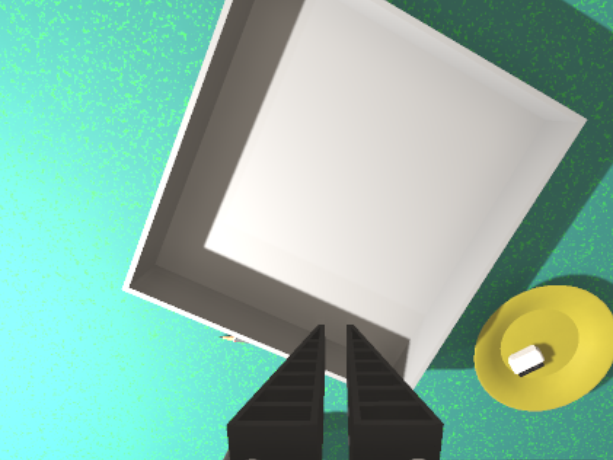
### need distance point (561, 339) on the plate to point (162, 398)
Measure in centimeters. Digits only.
47

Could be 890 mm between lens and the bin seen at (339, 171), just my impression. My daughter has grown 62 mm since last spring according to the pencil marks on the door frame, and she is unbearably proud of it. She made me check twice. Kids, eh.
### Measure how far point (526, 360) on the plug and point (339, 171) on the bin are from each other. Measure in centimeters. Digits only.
29.5

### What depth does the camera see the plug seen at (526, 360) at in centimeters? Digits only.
48

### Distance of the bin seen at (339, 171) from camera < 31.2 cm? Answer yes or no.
No.

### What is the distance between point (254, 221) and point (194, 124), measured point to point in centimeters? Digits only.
11.3

